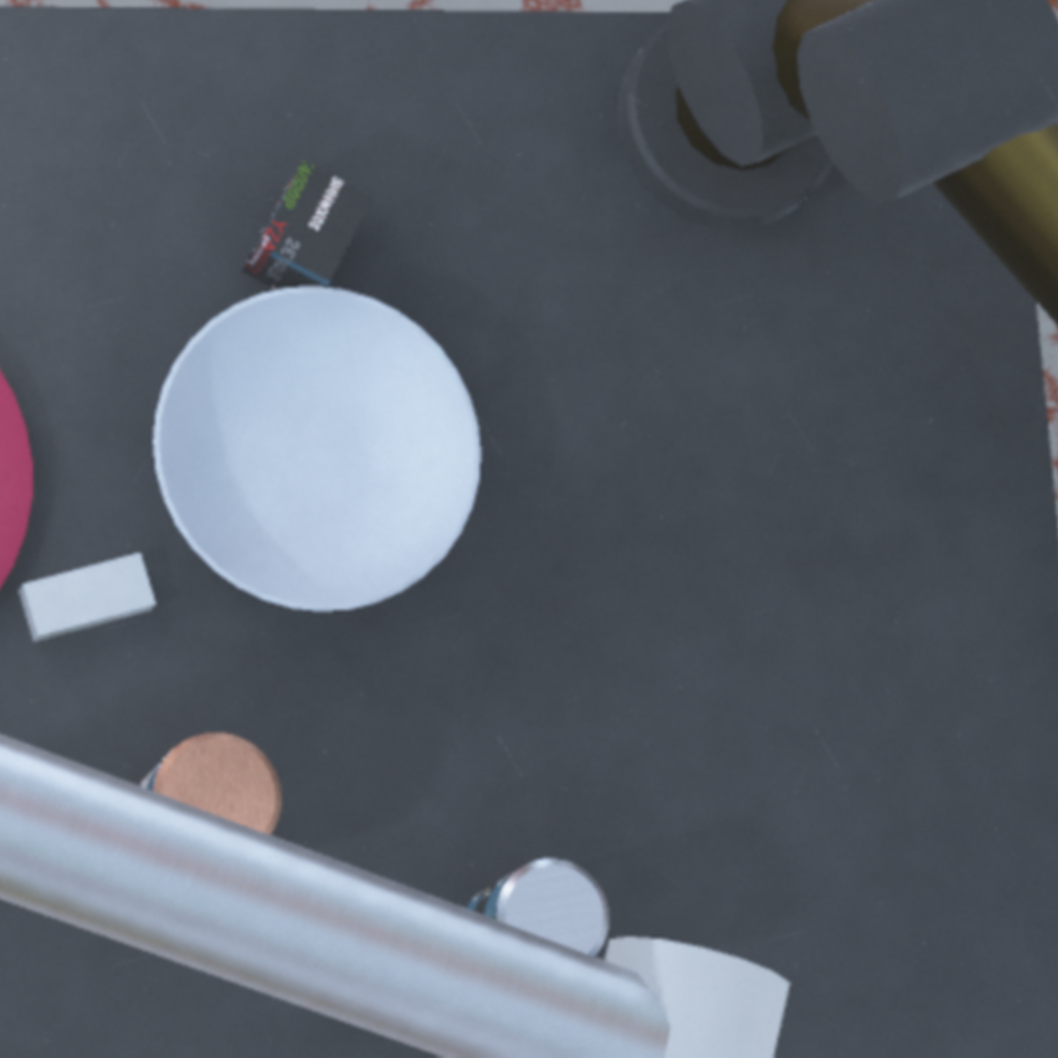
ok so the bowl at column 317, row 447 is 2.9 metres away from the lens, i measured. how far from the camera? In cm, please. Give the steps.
Distance ~ 290.0 cm, as given
No estimate is needed, so the answer is 290.0 cm.
